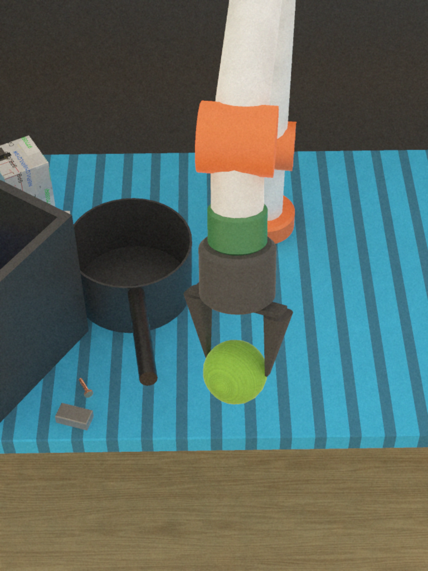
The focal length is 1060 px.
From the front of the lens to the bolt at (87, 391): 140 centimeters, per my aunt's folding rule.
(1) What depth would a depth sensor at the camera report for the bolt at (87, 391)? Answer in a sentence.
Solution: That's 140 centimeters.
